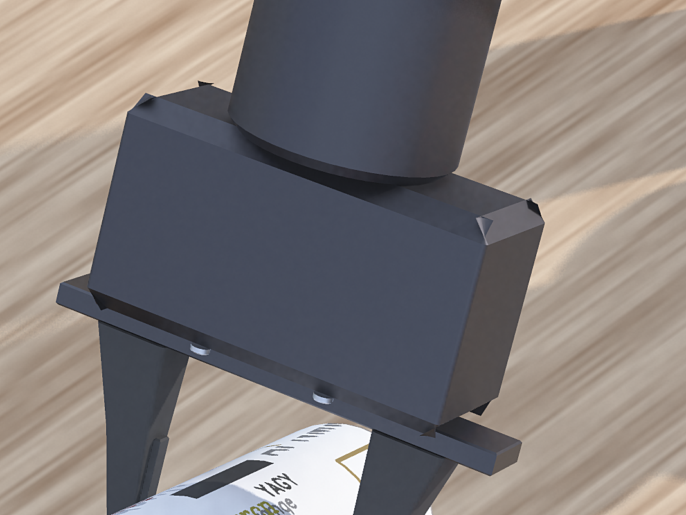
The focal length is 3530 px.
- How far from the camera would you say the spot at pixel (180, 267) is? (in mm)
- Around 842 millimeters
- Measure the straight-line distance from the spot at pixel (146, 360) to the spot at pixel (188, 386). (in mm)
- Around 253 millimeters
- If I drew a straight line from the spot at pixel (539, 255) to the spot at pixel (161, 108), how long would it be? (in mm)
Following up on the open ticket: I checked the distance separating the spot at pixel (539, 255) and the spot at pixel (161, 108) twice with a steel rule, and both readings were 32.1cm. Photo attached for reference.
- 321 millimeters
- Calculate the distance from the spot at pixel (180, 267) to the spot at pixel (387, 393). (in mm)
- Around 60 millimeters
